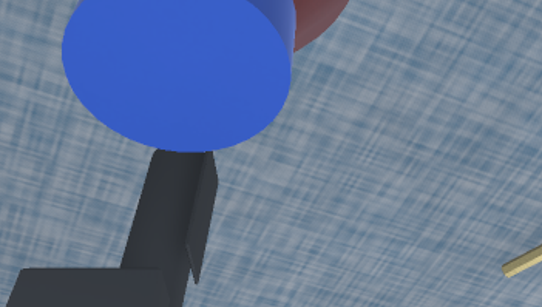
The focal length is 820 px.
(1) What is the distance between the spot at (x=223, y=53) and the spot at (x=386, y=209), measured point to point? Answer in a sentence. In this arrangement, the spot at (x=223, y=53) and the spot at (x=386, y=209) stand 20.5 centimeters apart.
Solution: The direct distance between the spot at (x=223, y=53) and the spot at (x=386, y=209) works out to 20.5 centimeters.
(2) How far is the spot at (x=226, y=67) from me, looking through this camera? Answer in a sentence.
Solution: The camera is separated from the spot at (x=226, y=67) by 12.2 centimeters.
